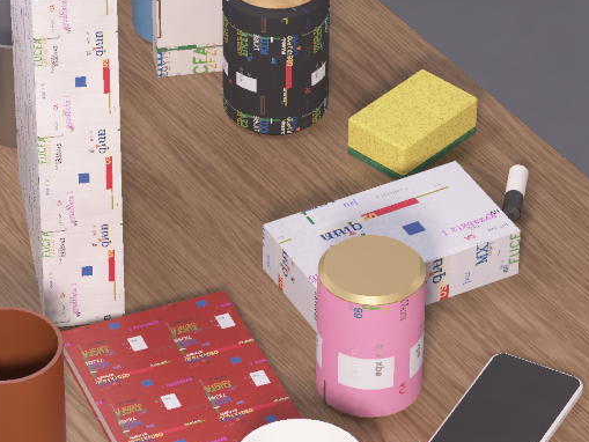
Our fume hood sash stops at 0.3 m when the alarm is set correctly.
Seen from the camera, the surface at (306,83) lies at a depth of 2.9 m.
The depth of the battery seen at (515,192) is 2.9 m.
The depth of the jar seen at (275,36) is 2.9 m.
